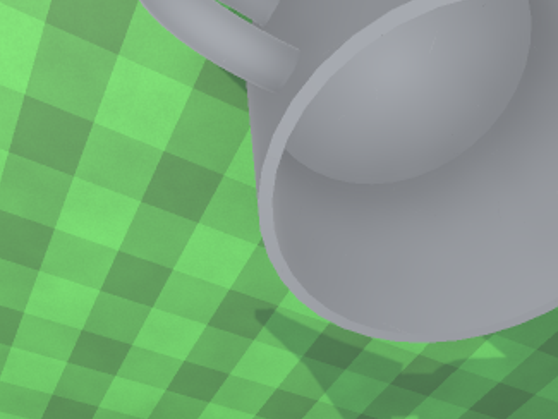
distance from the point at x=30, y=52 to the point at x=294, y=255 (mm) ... 103
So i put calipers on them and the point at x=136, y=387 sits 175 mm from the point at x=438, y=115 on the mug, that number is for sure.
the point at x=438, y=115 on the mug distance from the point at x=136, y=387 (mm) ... 175
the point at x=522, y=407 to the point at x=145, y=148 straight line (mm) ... 224
